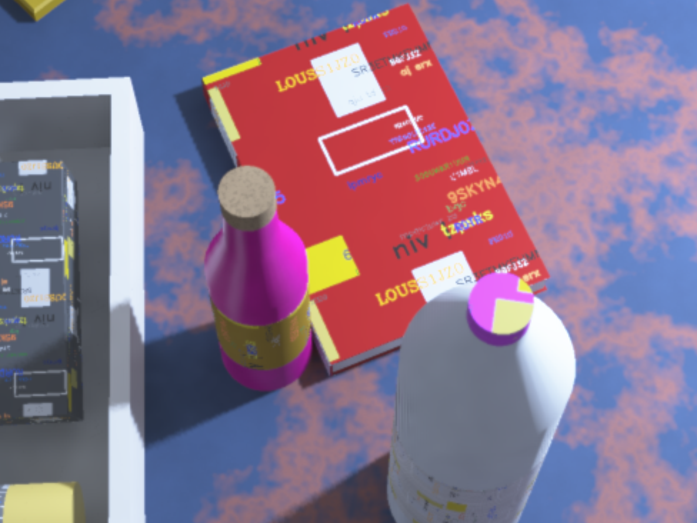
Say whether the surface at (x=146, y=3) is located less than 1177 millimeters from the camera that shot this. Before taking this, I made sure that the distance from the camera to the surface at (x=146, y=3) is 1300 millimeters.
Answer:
Nope.
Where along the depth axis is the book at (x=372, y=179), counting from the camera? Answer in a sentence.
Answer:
That's 1206 millimeters.
